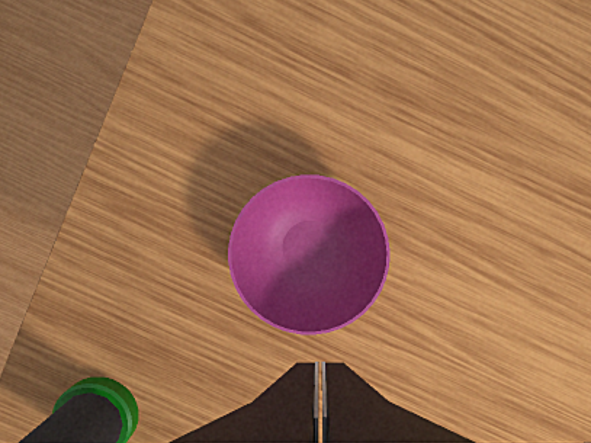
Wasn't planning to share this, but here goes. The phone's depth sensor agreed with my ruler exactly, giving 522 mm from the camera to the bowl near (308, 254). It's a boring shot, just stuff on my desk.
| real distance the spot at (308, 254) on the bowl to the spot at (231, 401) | 240 mm. |
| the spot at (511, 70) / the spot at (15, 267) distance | 1844 mm. |
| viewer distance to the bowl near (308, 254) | 522 mm. |
